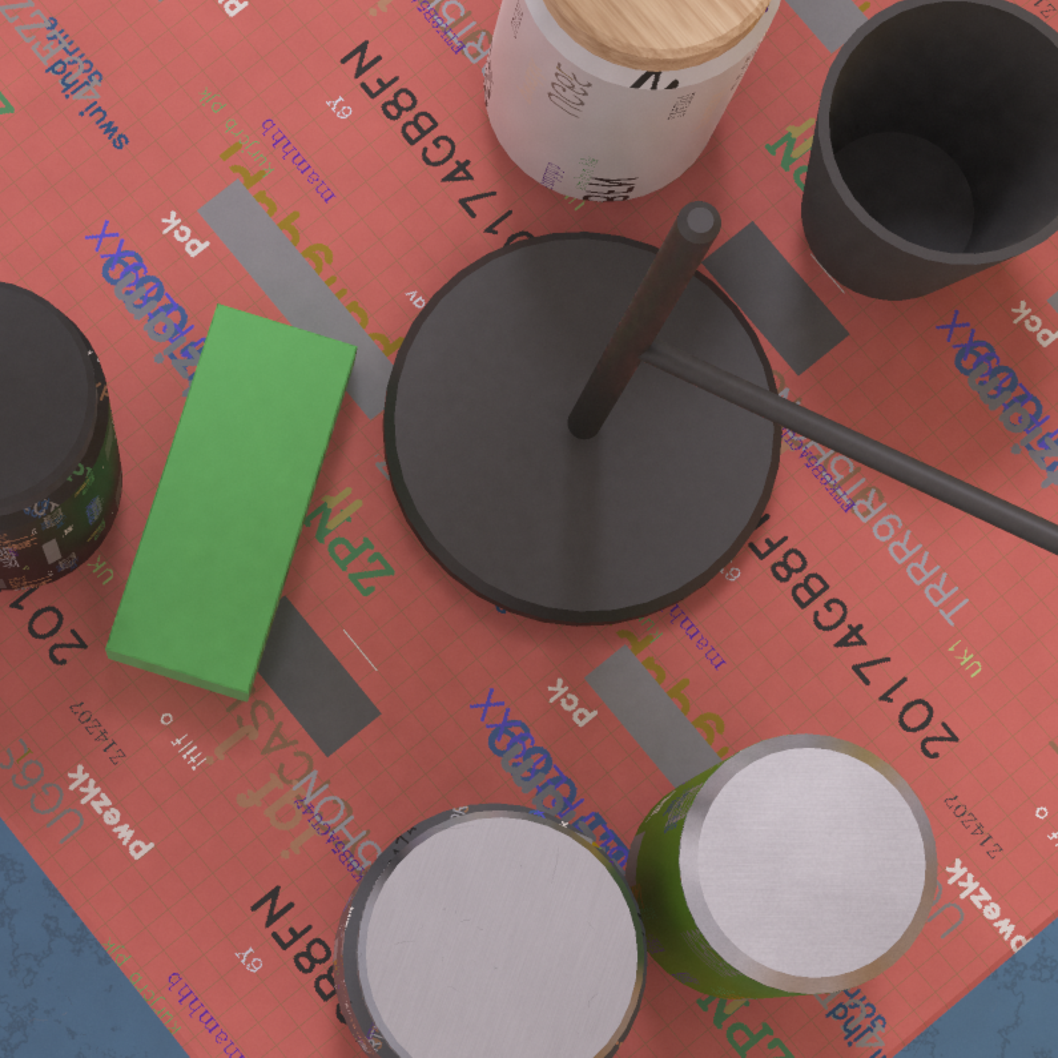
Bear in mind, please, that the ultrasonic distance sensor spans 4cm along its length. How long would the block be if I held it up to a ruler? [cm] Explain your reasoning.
Distance from the camera ≈ 91.8 cm
Endpoints: (175, 679), (286, 325)
Apparent size = √((286 − 175)² + (679 − 325)²) = 371 px
Focal length ≈ 3170 px
Actual size = distance from the camera × apparent size ÷ focal length = 91.8 × 371 ÷ 3170 = 10.7 cm
